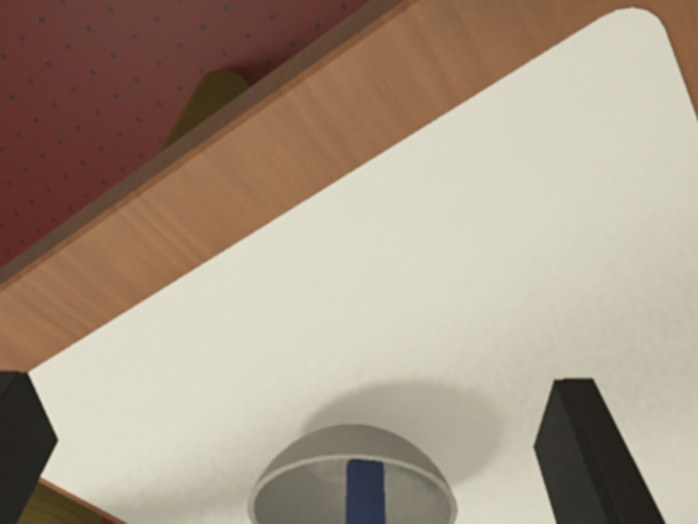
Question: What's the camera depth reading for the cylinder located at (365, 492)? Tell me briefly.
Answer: 27.4cm, roughly.

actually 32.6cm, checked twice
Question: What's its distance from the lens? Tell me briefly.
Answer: 32.6cm, as you mentioned.

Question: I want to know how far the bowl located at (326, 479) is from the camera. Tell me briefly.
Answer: It's 36.2cm away.

